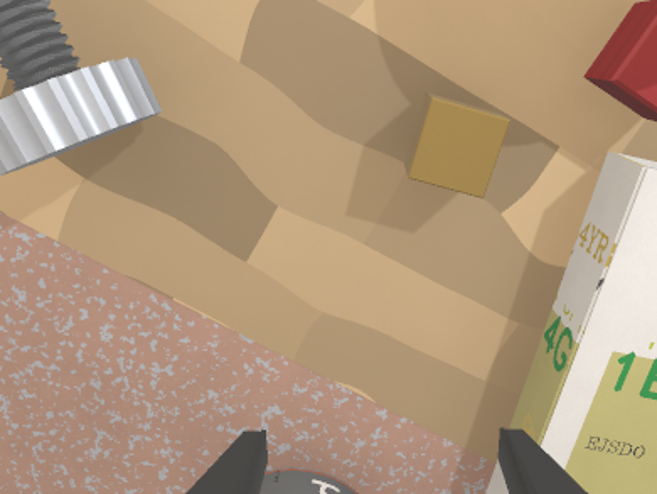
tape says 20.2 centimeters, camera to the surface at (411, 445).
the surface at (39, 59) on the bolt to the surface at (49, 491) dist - 15.5 centimeters
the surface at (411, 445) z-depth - 20.2 centimeters
